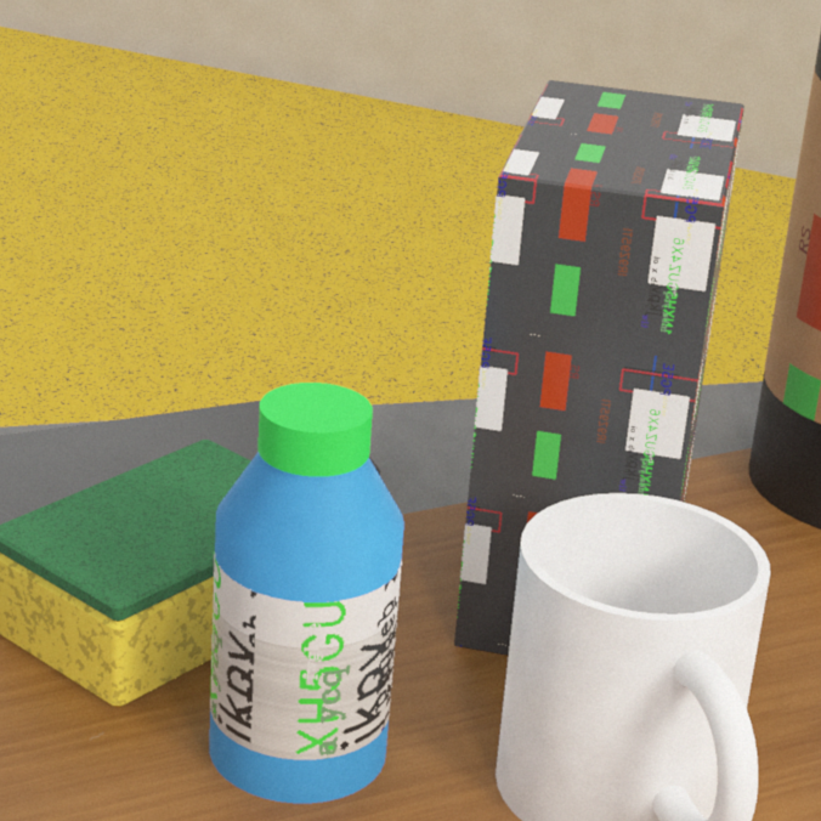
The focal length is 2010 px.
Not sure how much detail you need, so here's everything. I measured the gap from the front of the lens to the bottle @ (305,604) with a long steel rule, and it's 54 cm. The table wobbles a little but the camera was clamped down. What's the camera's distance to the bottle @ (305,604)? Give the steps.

Depth = 54.0 cm (as stated)
No estimate is needed, so the answer is 54.0 cm.
